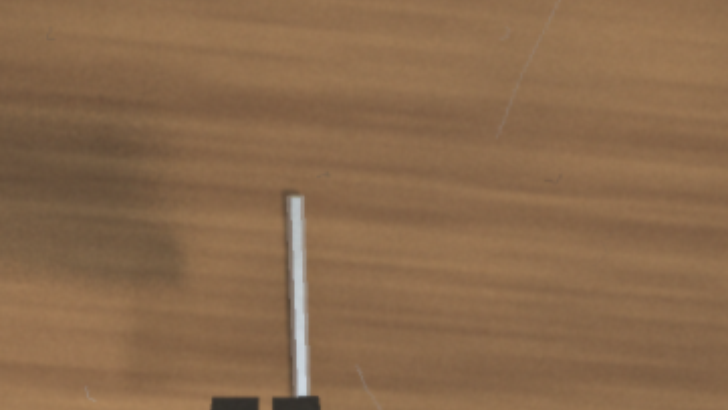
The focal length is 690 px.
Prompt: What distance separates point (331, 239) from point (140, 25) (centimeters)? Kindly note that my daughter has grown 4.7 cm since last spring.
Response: approx. 5.8 cm

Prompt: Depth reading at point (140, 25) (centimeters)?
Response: approx. 13.1 cm

